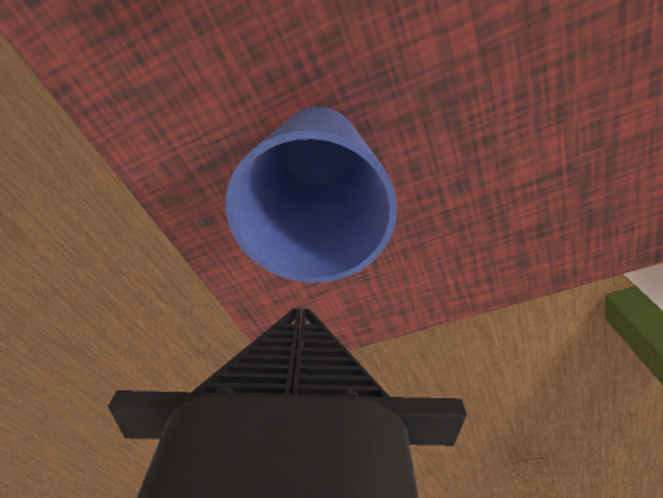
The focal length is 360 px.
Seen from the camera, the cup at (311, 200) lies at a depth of 8.5 inches.
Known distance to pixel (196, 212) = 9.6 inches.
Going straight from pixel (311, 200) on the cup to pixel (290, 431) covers 5.8 inches.
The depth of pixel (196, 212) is 9.6 inches.
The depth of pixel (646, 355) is 42.9 inches.
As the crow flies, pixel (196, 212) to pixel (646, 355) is 54.5 inches.
